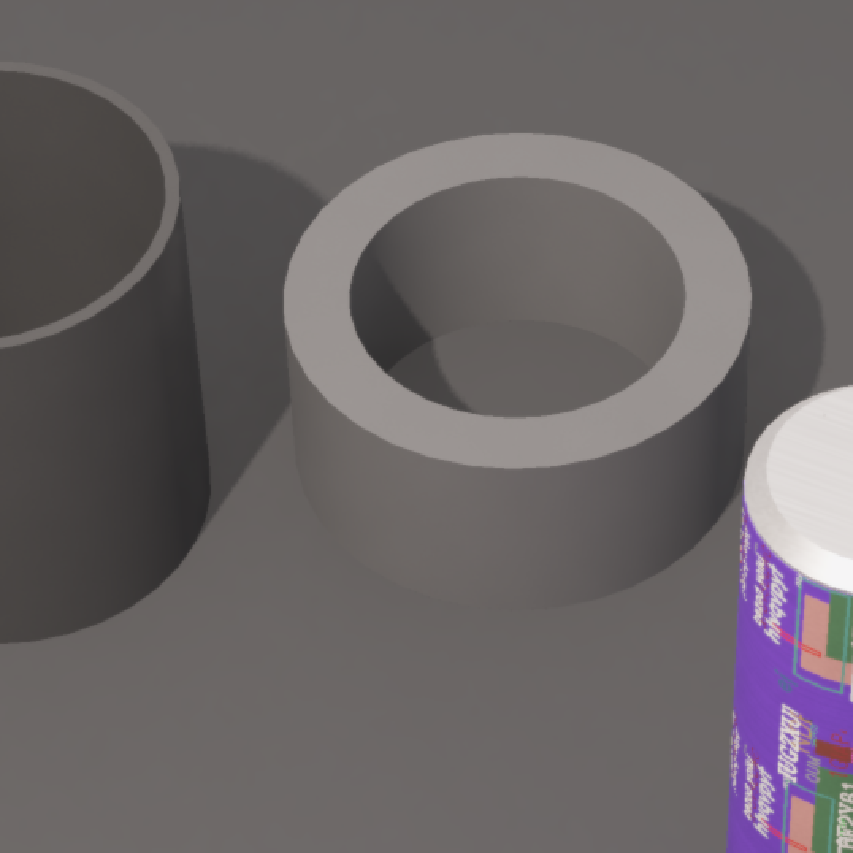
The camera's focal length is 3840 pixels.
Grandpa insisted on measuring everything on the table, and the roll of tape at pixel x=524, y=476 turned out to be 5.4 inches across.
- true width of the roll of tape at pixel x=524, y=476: 5.4 inches.
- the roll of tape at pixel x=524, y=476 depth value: 43.9 inches.
